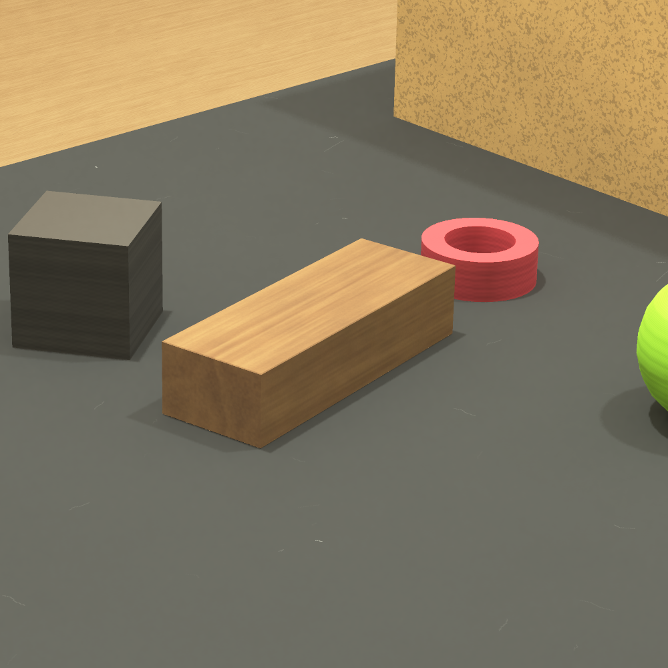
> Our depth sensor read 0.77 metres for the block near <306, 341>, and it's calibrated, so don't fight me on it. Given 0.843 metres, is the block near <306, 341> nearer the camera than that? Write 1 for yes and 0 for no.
1
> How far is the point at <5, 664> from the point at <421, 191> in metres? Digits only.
0.383
